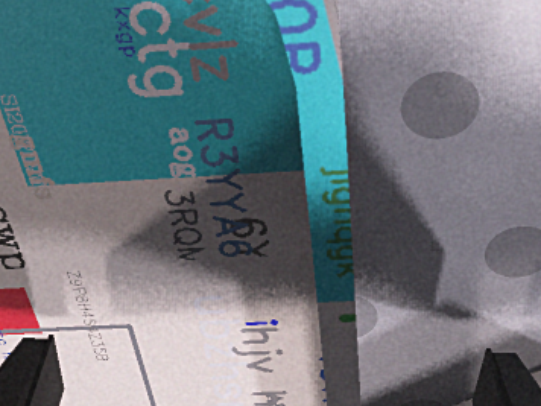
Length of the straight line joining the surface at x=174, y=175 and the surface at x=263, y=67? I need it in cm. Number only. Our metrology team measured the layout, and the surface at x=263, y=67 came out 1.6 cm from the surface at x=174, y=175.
1.6
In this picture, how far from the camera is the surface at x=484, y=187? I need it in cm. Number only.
8.3
